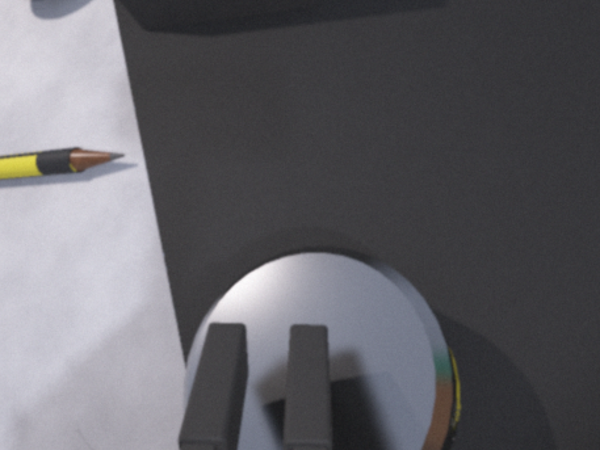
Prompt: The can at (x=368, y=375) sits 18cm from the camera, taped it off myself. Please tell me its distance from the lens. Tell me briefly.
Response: 18cm, as you mentioned.

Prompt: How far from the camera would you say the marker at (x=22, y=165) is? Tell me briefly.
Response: It's 34cm away.

